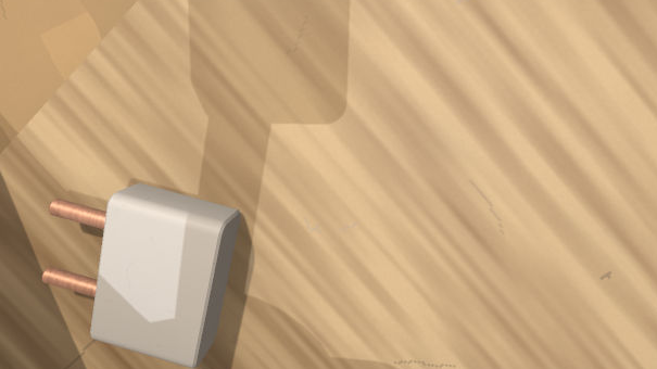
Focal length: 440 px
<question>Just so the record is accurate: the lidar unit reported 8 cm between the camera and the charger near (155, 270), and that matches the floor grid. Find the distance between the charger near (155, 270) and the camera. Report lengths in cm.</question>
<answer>8 cm</answer>
